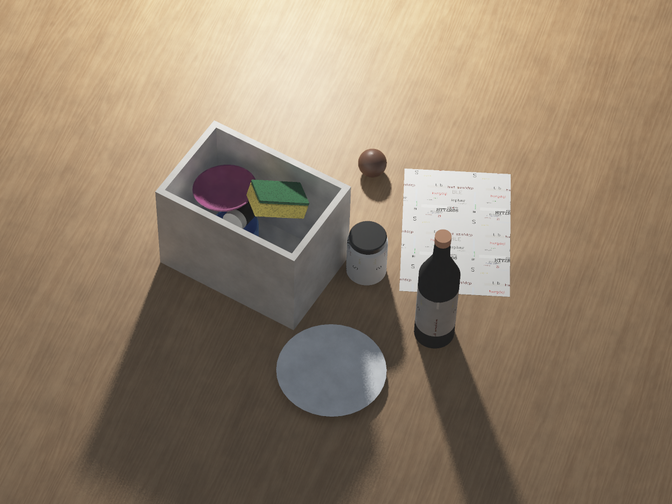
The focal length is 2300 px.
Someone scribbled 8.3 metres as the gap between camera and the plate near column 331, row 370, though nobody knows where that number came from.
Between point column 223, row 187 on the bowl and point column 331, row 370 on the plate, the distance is 0.4 metres.
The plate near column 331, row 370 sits 4.3 metres from the camera.
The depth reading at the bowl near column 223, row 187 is 4.3 metres.
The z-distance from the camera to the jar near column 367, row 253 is 4.3 metres.
